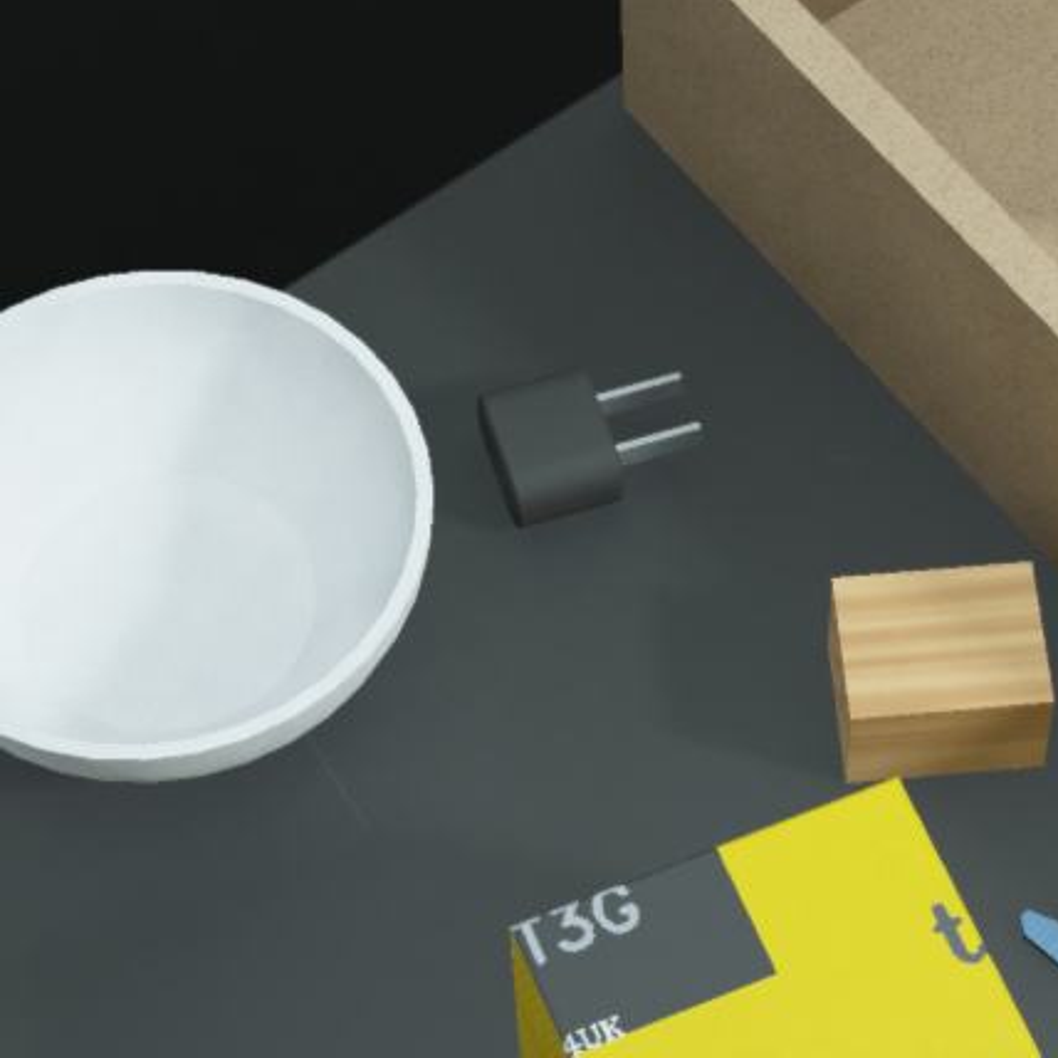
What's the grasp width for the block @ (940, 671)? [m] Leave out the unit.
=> 0.041
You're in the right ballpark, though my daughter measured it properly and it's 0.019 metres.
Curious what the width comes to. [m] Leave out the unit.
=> 0.019
